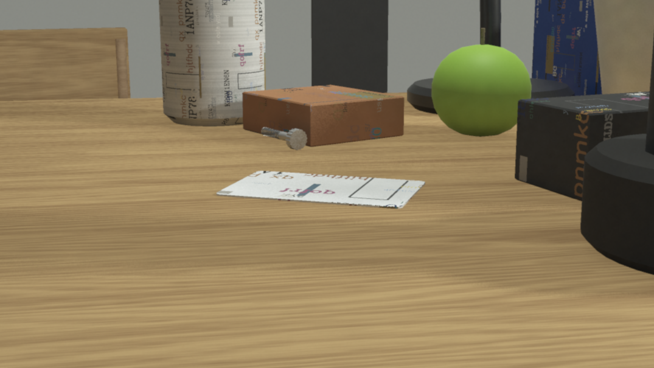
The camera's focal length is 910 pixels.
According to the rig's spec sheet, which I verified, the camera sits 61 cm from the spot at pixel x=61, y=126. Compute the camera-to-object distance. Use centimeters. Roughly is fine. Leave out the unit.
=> 61
